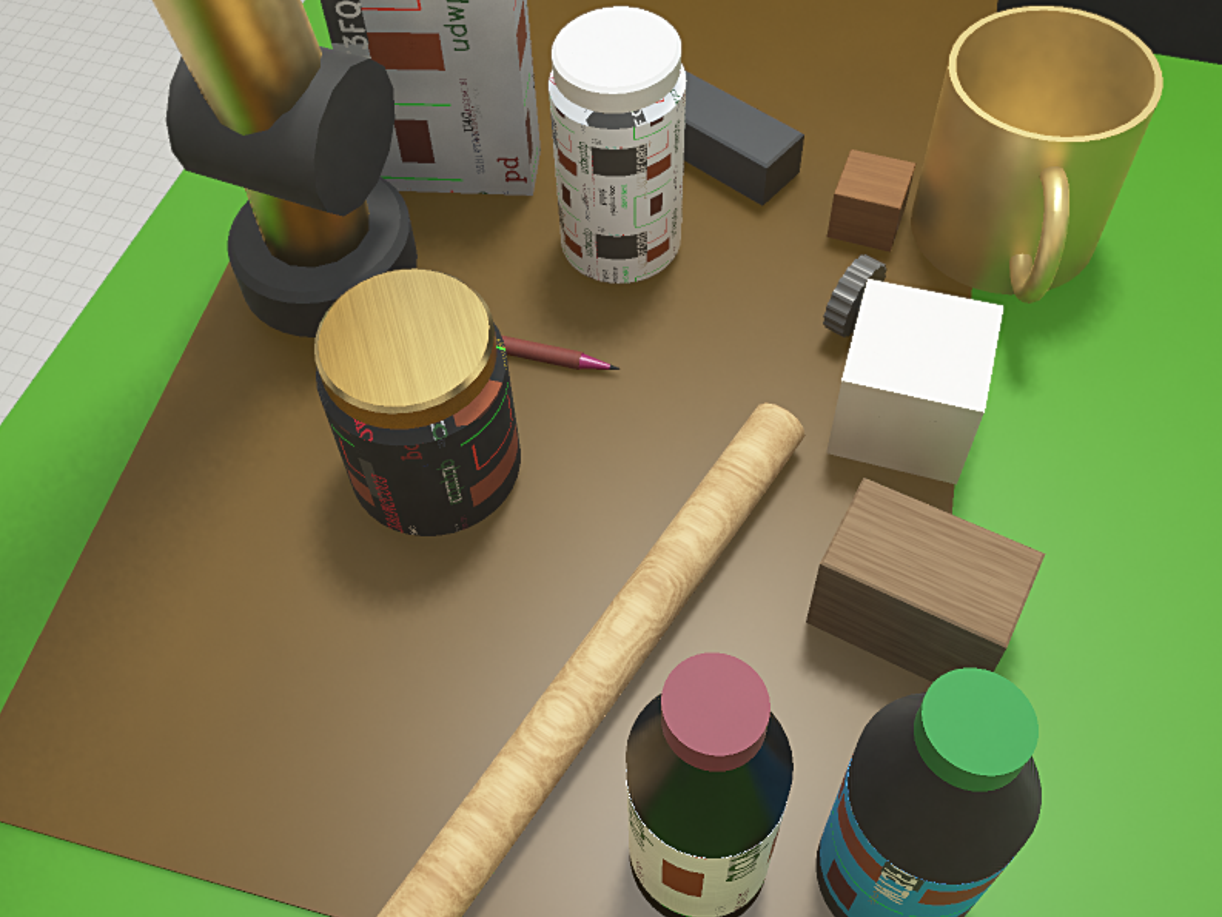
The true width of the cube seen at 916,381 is 5.6 centimeters.
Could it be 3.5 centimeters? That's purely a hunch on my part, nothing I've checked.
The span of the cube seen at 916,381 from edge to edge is 5.6 centimeters.
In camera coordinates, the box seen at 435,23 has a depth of 59.8 centimeters.
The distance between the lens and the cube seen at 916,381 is 52.4 centimeters.
